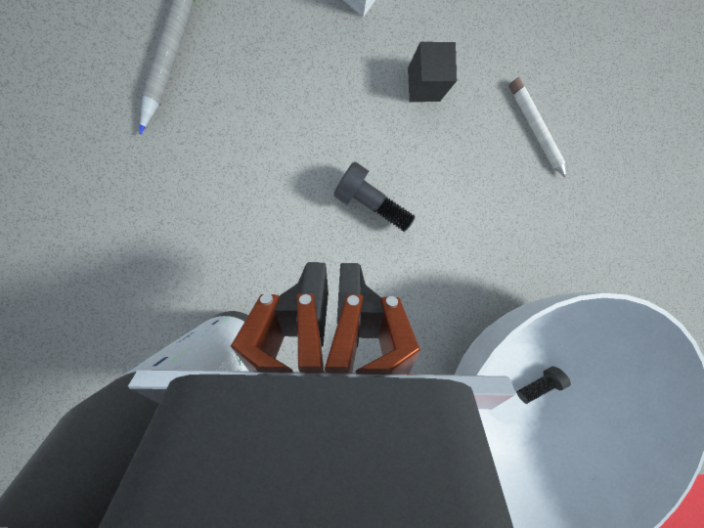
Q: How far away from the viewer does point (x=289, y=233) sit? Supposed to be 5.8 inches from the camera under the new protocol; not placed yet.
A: 8 inches
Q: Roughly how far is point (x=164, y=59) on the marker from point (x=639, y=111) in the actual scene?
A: 15.7 inches
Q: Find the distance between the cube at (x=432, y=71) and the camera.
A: 7.1 inches
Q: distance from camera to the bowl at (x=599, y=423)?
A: 8.9 inches
